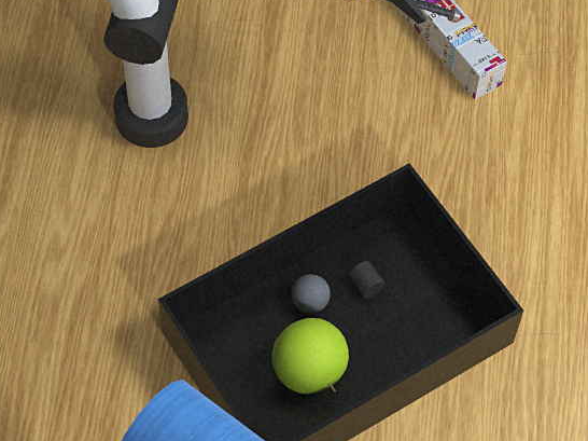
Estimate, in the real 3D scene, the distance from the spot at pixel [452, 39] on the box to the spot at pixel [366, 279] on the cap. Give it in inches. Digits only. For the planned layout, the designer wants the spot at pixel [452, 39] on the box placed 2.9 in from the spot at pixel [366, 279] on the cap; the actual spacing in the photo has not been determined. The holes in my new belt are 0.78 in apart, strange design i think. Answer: 12.1
